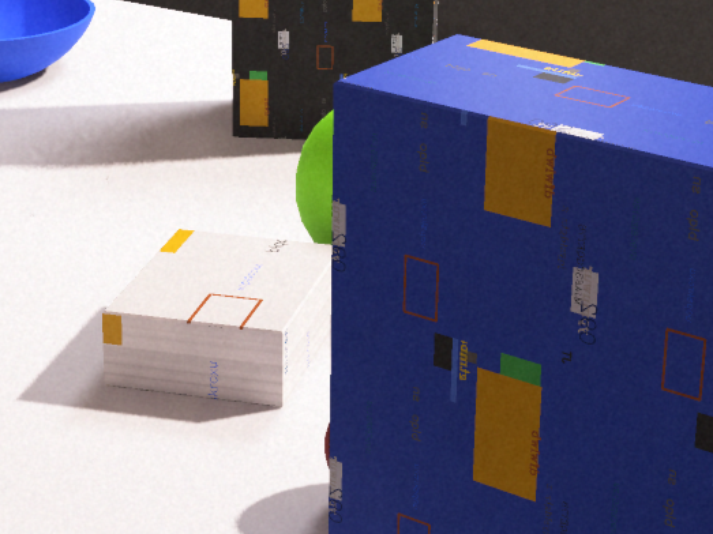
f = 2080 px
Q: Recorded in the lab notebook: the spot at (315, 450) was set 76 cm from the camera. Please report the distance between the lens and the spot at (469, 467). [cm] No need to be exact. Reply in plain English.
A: The camera is 60 cm from the spot at (469, 467).
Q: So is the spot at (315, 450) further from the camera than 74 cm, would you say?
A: Yes
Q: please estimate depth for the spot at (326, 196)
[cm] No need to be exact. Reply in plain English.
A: The camera is 87 cm from the spot at (326, 196).
